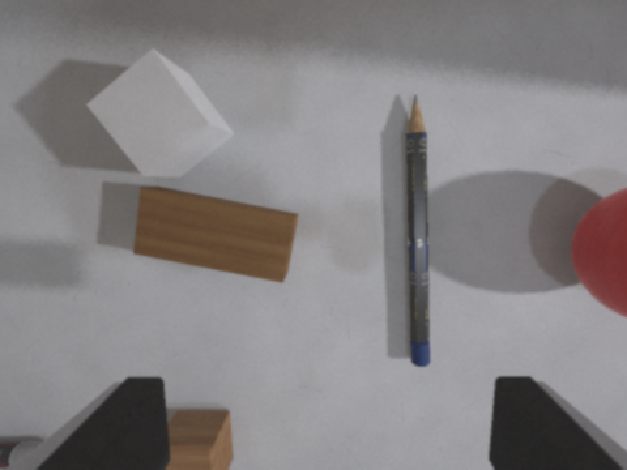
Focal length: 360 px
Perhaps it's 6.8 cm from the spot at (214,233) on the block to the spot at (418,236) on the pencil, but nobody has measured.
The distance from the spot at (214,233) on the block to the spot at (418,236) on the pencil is 9.1 cm.
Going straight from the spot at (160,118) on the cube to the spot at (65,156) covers 7.1 cm.
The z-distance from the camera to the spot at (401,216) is 16.8 cm.
